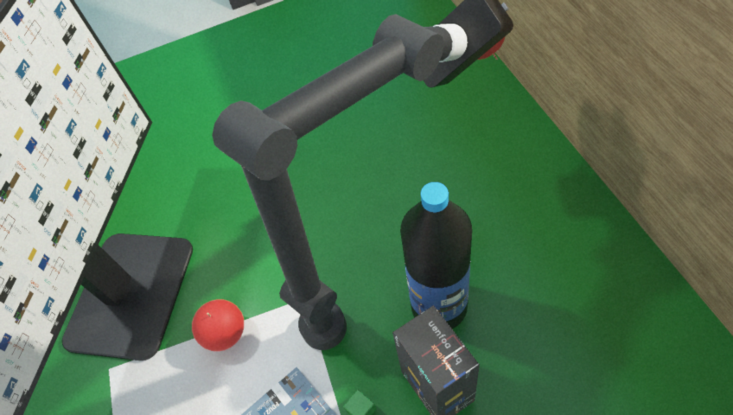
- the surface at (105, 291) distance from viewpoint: 928 millimeters
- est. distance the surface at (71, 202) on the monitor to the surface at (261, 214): 360 millimeters
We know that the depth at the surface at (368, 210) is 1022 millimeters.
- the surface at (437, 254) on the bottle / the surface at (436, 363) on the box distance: 131 millimeters
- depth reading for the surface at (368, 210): 1022 millimeters
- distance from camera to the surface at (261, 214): 627 millimeters
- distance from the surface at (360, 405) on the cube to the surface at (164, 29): 2110 millimeters
